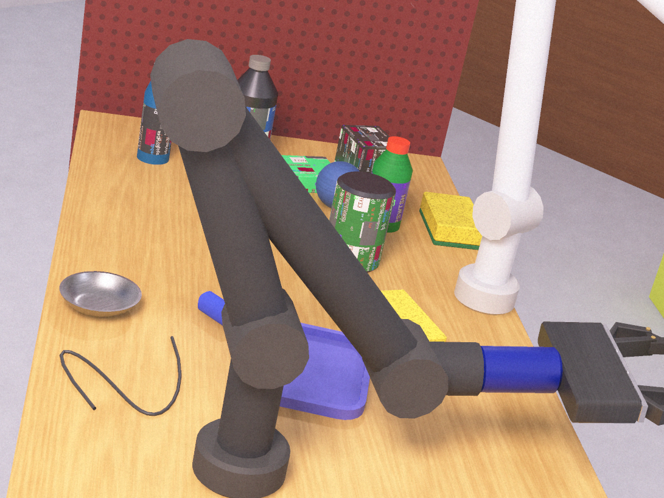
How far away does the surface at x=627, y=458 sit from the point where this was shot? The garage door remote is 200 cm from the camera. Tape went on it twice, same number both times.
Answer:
around 293 cm
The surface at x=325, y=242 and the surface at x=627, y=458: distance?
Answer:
around 210.3 cm
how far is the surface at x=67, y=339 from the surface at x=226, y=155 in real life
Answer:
around 41.1 cm
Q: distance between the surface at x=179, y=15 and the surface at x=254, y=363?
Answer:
around 93.7 cm
